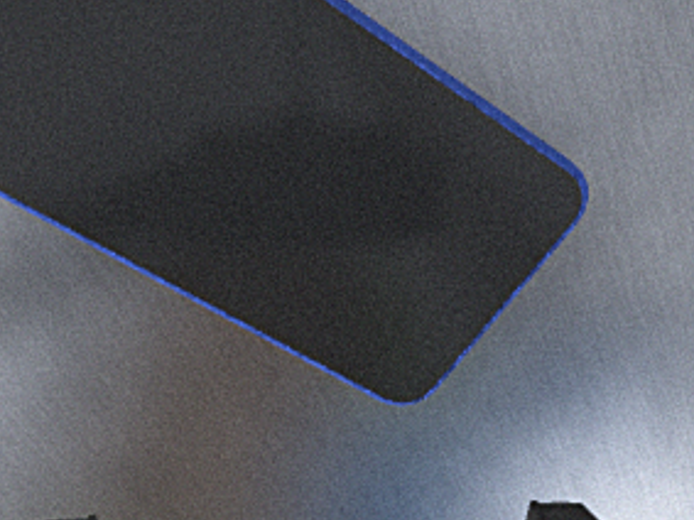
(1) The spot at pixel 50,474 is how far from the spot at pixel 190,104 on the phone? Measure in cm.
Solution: About 11.2 cm
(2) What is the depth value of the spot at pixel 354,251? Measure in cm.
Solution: About 16.3 cm
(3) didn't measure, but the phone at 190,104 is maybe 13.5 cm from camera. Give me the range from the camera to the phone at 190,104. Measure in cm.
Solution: About 14.8 cm
